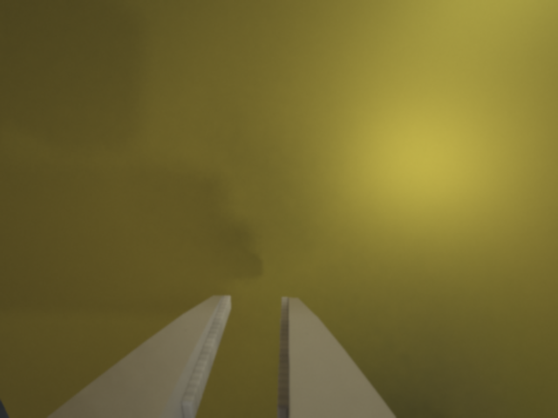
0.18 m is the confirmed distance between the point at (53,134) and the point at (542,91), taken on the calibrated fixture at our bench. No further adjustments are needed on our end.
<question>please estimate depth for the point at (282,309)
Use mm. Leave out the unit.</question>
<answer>81</answer>
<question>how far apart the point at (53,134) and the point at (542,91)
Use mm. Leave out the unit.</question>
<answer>180</answer>
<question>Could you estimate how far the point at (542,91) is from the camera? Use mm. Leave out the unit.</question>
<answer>85</answer>
